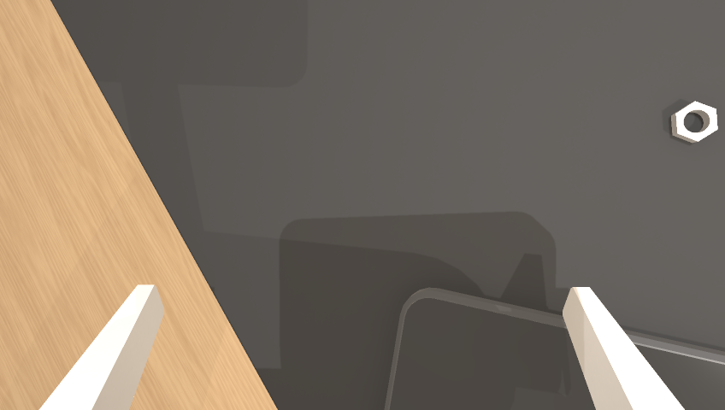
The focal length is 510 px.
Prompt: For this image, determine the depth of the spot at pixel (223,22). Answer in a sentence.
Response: The spot at pixel (223,22) sits 7.3 inches from the camera.

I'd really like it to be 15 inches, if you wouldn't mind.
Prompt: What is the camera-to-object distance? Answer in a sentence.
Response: The spot at pixel (223,22) has a depth from the camera of 7.3 inches.

